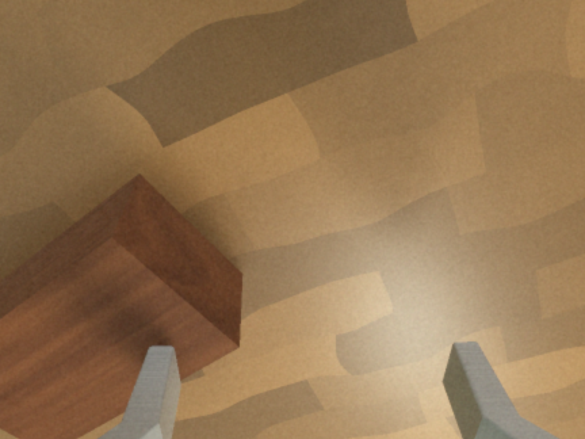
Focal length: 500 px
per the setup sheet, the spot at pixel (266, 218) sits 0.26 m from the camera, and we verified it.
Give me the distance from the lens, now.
0.26 m

